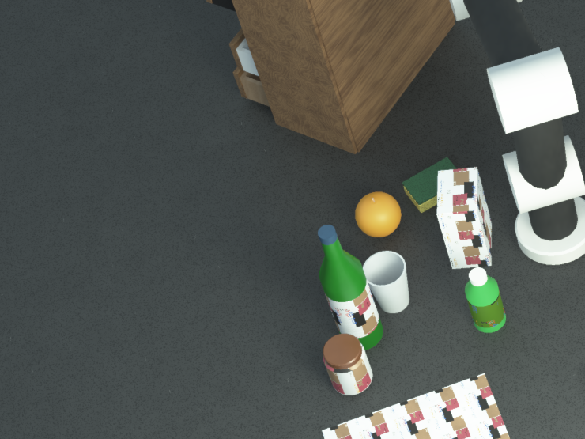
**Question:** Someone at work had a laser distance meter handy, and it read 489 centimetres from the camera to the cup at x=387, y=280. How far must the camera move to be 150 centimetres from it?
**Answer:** That comes to 339 centimetres.

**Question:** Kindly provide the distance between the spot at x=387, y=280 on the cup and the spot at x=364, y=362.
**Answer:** Straight line: 25 centimetres.

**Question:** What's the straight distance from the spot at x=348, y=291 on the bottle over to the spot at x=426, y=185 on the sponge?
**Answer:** 46 centimetres

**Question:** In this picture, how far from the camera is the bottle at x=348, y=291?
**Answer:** It's 467 centimetres away.

